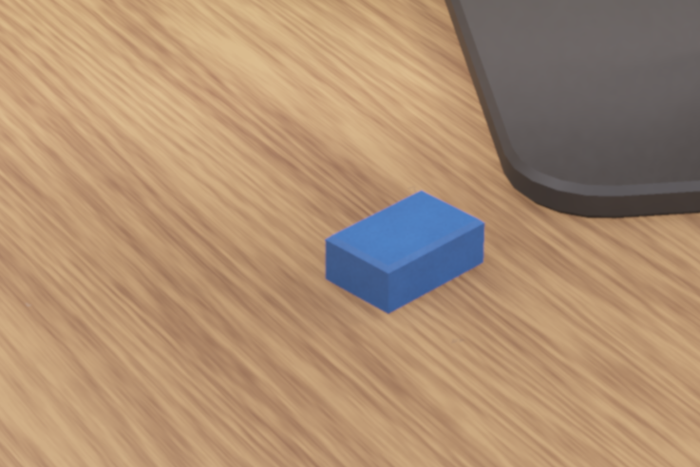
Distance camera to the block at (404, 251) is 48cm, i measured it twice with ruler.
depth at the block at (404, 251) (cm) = 48
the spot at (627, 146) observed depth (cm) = 52.5
